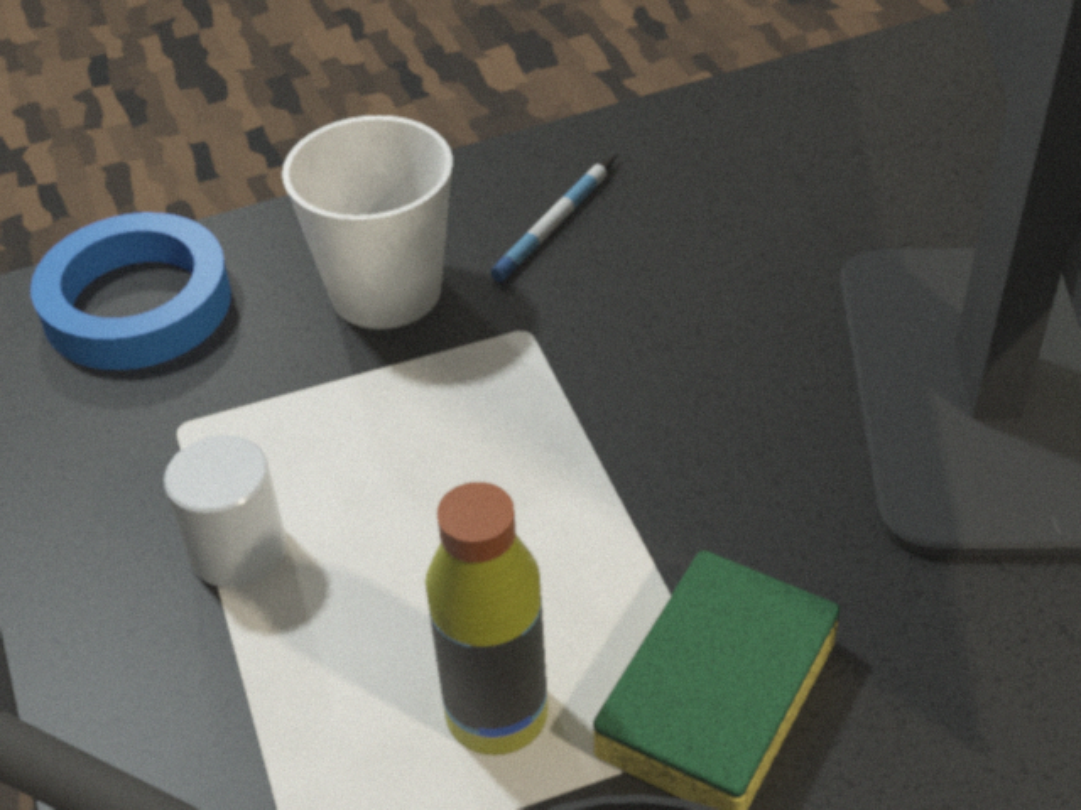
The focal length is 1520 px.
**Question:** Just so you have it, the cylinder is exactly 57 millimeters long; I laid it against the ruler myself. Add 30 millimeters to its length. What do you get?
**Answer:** That comes to 87 millimeters.

